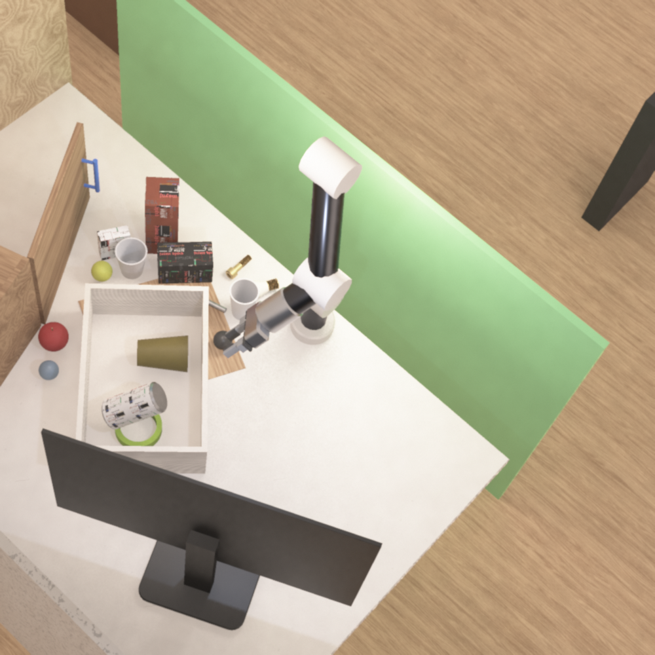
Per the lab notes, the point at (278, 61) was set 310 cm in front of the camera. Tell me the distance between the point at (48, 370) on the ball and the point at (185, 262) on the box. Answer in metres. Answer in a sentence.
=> It comes to 0.3 m.
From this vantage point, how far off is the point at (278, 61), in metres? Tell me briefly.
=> Based on your figure, 3.1 m.
